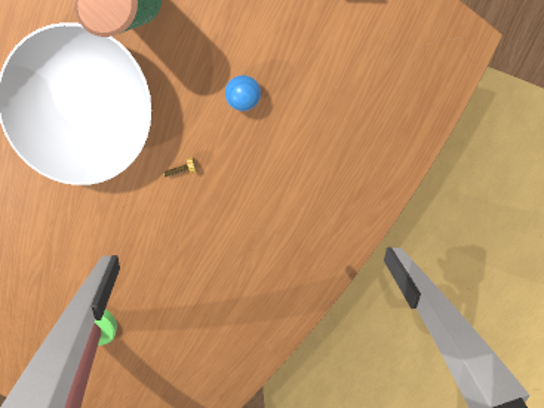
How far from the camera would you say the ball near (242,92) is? 40 cm
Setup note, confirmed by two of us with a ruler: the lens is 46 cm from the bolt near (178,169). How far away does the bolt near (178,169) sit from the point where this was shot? 46 cm
